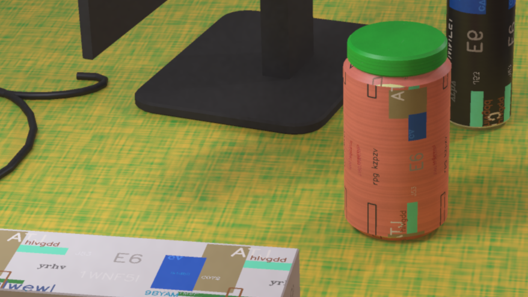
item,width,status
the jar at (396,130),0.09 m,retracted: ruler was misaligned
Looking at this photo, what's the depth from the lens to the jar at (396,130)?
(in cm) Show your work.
Real size ≈ 7.3 cm
Opposite edges: (343, 130), (449, 130)
Apparent size = 449 − 343 = 106 px
Focal length ≈ 1730 px
Depth = focal length × real size / apparent size = 1730 × 7.3 / 106 = 119.1 cm
